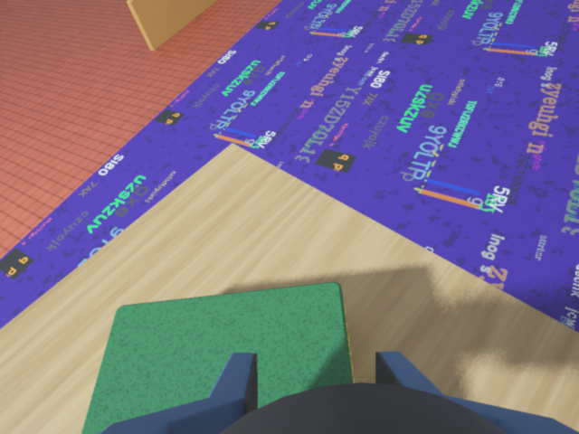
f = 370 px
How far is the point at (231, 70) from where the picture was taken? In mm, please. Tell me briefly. 330 millimetres or so.
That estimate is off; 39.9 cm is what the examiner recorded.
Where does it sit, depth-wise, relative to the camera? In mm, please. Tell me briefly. 399 millimetres from the camera.
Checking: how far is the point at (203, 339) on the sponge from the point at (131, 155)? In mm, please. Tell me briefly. 223 millimetres
